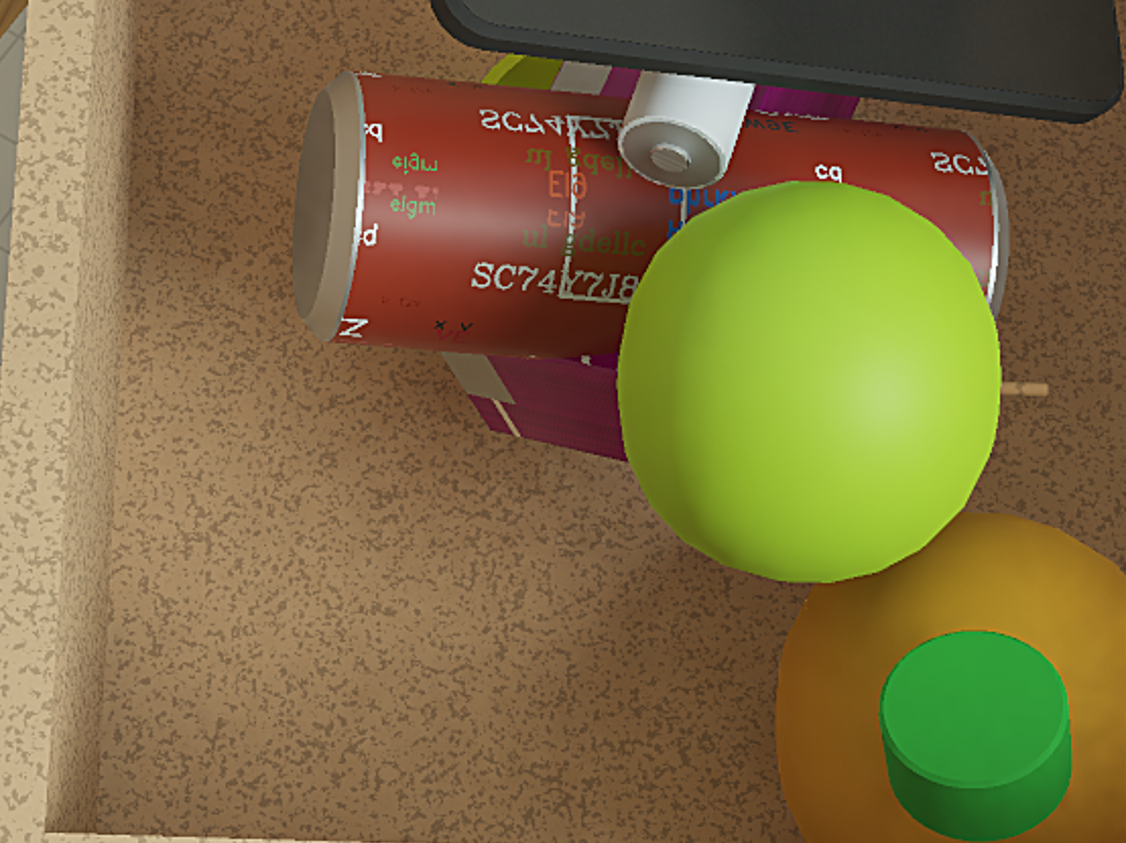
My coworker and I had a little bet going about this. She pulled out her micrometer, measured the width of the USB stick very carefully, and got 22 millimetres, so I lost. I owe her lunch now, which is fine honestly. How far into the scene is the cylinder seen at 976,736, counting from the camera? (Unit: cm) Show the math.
Real size ≈ 3.1 cm
Endpoints: (882, 742), (1069, 729)
Size in the image = sqrt((1069 - 882)^2 + (742 - 729)^2) = 187 px
Focal length ≈ 2830 px
Distance from the camera = focal length * real size / size in the image = 2830 * 3.1 / 187 = 46.9 cm
